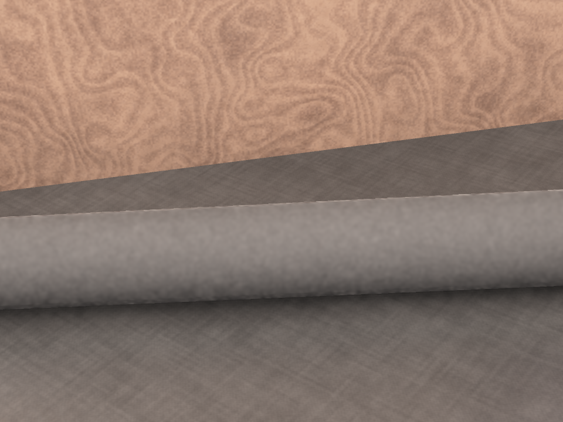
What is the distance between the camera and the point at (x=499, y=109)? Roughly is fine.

The depth is 0.32m.

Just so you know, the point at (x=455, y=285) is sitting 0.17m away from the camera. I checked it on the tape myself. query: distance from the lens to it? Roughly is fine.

0.17m.

